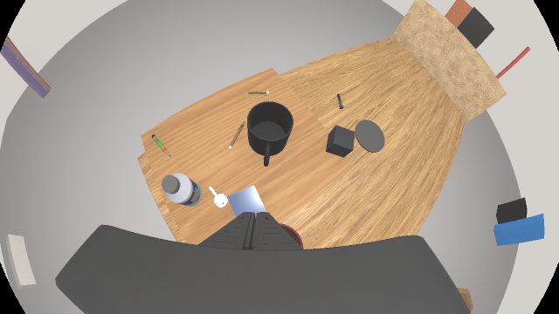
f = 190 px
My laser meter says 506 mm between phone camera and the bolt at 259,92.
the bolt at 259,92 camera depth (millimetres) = 506
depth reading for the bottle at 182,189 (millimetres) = 306
